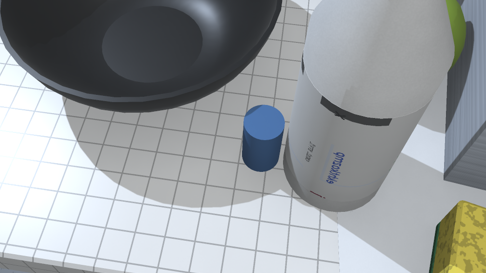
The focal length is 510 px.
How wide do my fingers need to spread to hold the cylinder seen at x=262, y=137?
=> approximately 2.1 cm
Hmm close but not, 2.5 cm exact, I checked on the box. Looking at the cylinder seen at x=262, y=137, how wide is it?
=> 2.5 cm
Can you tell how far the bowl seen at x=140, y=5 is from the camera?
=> approximately 44.3 cm
